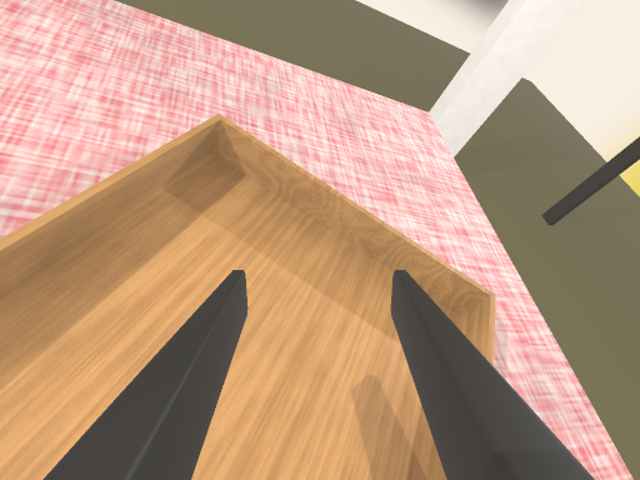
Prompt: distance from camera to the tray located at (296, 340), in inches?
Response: 8

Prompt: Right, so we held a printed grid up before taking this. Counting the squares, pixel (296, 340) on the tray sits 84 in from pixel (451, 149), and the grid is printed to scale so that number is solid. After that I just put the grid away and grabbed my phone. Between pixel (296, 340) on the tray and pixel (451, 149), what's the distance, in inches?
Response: 84

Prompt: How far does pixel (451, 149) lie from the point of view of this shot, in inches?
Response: 83.1

